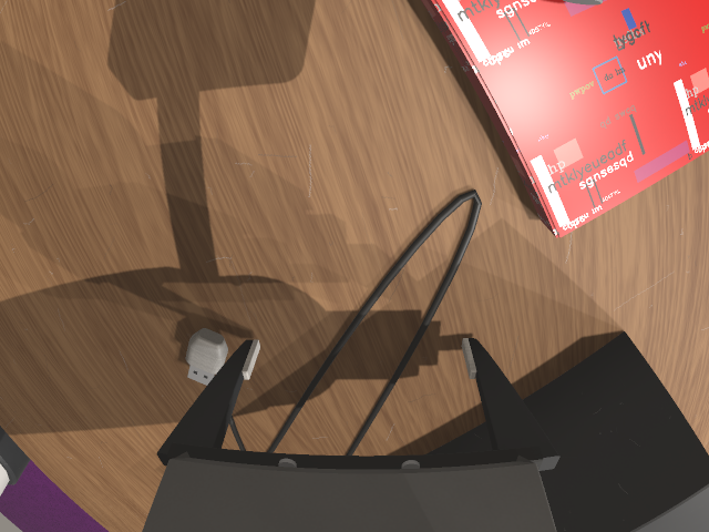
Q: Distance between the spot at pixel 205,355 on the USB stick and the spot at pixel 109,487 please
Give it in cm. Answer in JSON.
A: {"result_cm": 21}
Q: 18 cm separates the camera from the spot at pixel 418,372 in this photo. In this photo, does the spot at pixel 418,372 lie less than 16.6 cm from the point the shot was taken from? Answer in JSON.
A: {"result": false}
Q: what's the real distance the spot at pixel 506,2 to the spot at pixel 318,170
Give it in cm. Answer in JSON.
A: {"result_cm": 8.1}
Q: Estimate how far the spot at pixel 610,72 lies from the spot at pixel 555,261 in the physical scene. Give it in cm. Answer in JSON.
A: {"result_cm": 7.6}
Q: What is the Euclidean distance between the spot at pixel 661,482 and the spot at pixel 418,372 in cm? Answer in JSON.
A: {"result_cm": 11.2}
